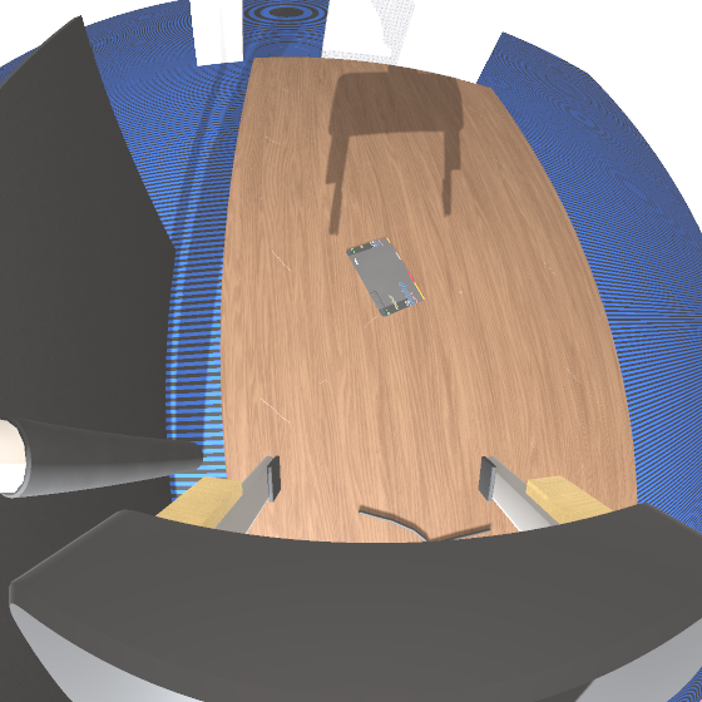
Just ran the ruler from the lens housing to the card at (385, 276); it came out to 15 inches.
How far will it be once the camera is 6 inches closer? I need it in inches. It works out to 9 inches.
